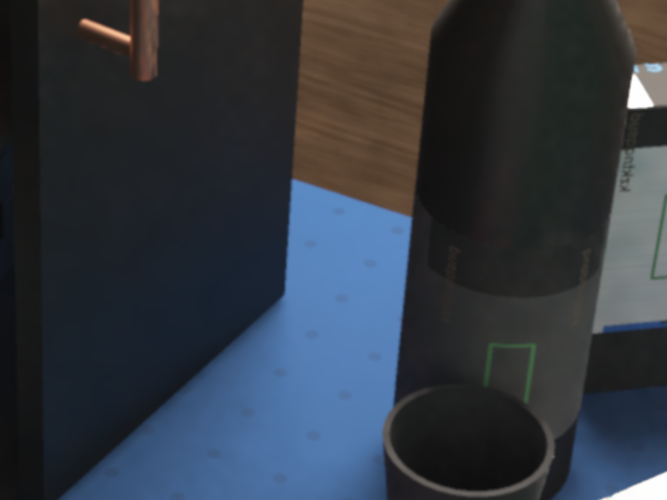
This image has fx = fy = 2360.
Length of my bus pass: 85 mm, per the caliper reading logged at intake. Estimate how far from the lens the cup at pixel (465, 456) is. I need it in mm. 1058
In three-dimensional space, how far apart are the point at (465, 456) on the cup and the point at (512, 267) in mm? 96
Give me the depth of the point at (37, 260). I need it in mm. 1001
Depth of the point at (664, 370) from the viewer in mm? 1183
